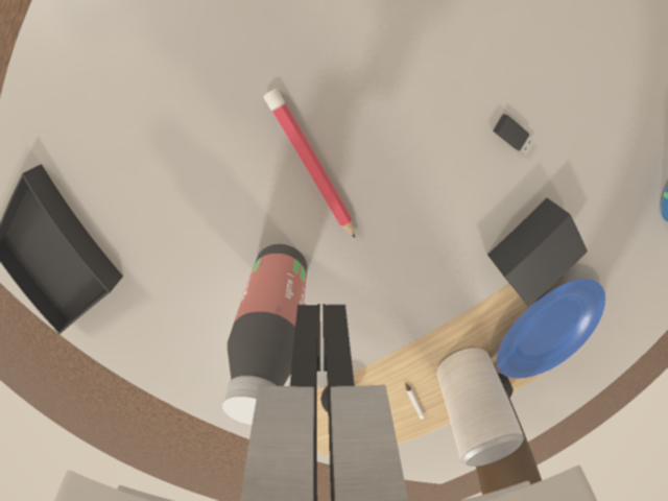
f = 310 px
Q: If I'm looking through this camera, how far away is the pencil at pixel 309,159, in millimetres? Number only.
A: 202
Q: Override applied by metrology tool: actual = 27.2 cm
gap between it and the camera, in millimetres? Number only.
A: 272
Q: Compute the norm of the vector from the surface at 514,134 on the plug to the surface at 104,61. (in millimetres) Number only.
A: 427
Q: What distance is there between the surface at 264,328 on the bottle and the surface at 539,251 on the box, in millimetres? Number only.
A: 283
